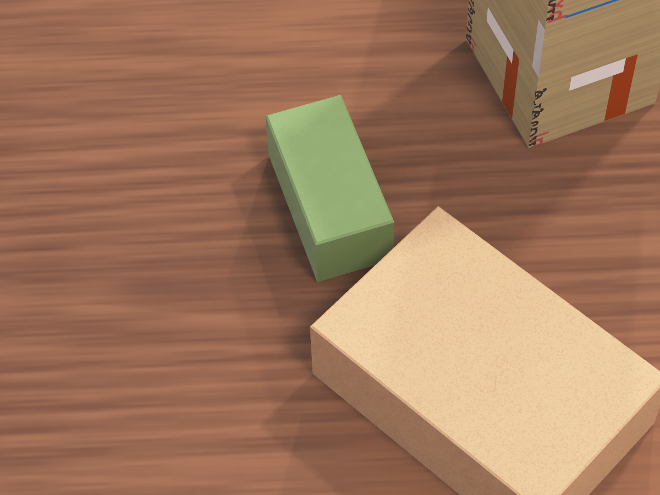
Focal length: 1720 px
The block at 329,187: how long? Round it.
0.08 meters
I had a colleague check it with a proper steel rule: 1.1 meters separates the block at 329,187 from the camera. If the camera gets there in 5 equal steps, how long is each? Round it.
0.22 meters
